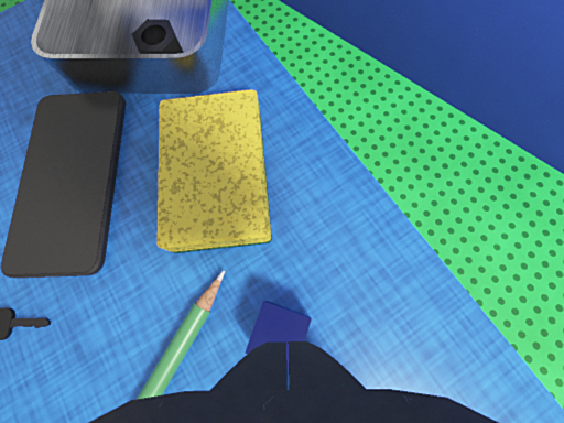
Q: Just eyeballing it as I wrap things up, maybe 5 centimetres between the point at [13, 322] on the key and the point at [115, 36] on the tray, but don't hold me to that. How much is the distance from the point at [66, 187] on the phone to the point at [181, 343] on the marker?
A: 14 centimetres
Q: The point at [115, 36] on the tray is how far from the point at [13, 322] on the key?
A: 24 centimetres
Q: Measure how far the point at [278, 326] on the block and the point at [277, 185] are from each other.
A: 10 centimetres
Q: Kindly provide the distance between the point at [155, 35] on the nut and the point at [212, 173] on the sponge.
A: 15 centimetres
